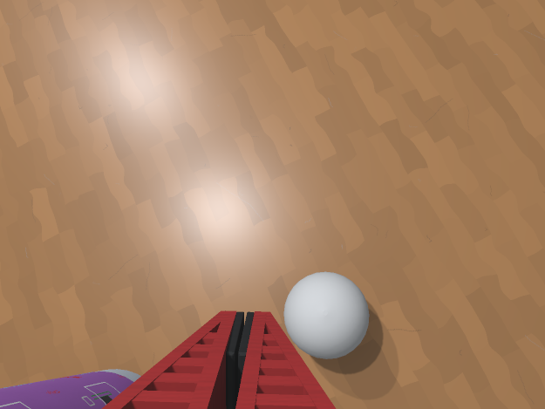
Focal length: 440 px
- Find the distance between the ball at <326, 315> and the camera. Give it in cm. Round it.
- 19 cm
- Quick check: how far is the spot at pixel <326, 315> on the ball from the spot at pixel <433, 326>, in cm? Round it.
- 7 cm
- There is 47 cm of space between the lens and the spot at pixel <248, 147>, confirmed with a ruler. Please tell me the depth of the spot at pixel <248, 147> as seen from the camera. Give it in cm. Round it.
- 47 cm
